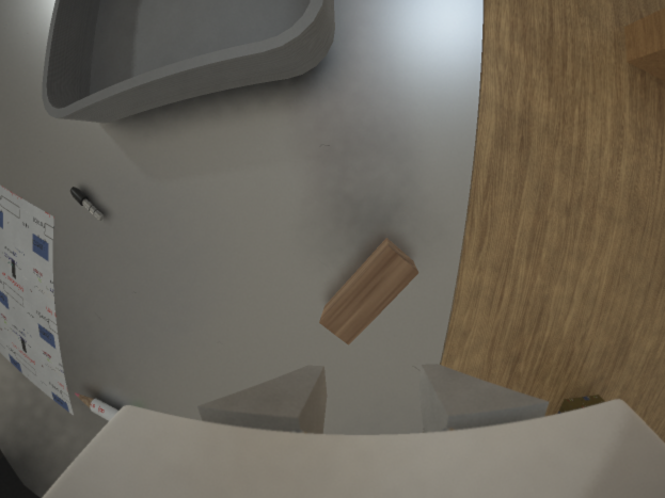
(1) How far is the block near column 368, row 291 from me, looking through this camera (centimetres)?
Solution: Somewhere near 21.4 cm.
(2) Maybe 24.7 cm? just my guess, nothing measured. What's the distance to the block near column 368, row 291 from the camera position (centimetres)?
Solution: Somewhere near 21.4 cm.
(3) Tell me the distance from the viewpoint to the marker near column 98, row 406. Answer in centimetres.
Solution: Its depth is about 30.5 cm.
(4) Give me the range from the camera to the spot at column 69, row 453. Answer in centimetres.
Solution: That's 38.2 cm.
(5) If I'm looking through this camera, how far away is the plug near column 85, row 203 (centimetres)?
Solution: Looks like 25 cm.
